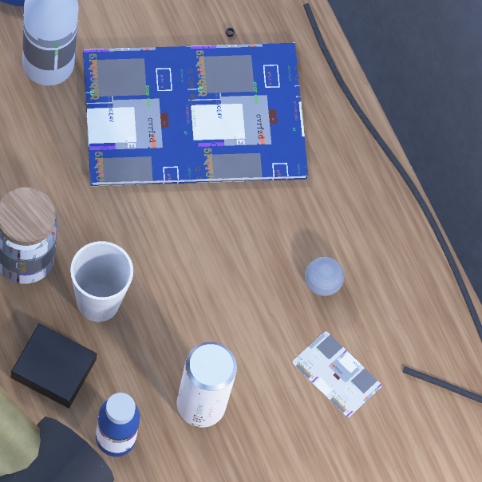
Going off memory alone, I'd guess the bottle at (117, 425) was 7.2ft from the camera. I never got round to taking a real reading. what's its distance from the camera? Estimated at 8.1ft.
